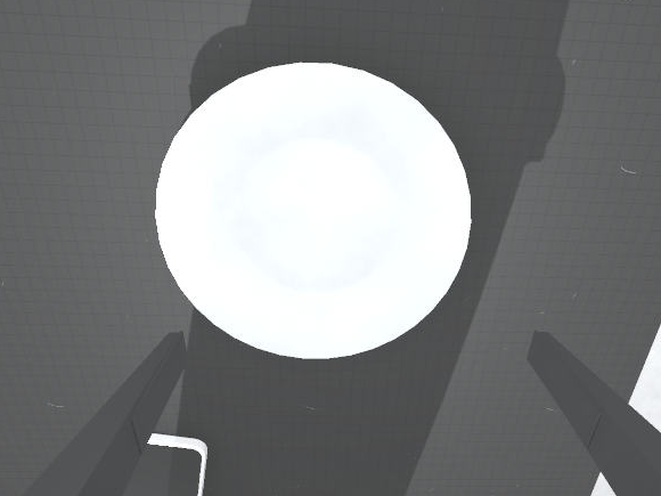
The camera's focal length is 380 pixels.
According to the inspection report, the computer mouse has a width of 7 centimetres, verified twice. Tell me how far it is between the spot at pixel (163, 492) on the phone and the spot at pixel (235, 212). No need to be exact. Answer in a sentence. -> The spot at pixel (163, 492) on the phone and the spot at pixel (235, 212) are 23 centimetres apart.
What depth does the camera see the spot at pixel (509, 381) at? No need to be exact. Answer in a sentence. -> The camera sees the spot at pixel (509, 381) at a depth of 26 centimetres.
